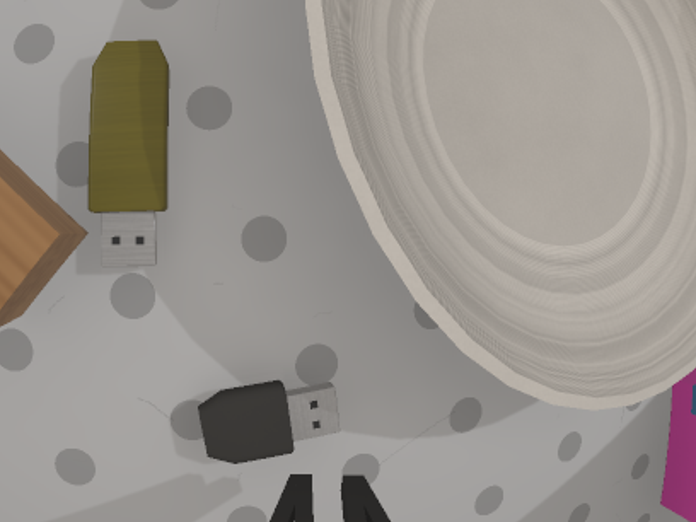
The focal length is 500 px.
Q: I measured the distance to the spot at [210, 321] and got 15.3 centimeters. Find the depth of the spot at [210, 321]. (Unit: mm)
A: 153
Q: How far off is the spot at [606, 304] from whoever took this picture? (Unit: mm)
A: 178
